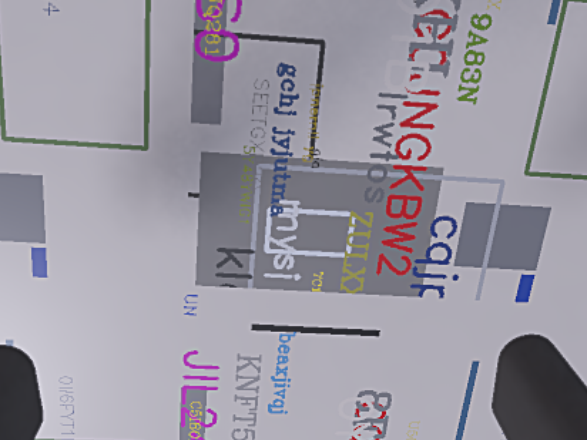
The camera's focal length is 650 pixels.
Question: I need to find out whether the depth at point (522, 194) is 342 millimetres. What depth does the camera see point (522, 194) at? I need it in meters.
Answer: around 0.157 meters

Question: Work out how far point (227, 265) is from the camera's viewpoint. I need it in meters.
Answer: around 0.157 meters

